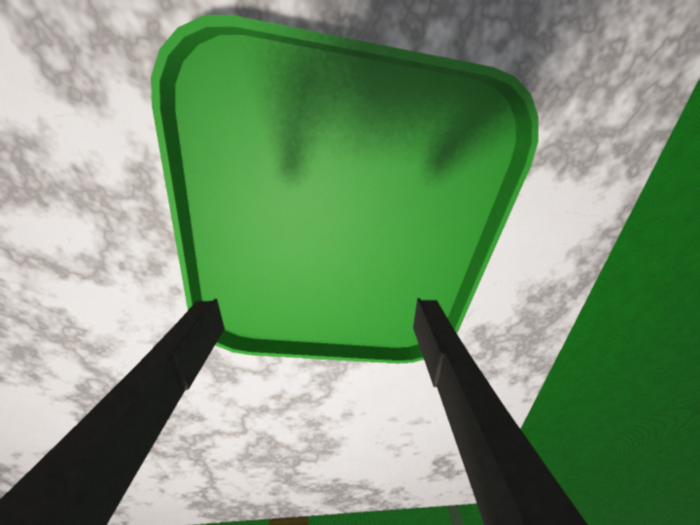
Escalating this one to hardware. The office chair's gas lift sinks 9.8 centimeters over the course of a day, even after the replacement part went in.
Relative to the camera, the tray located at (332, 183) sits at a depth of 20.1 centimeters.
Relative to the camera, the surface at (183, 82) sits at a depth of 16.7 centimeters.
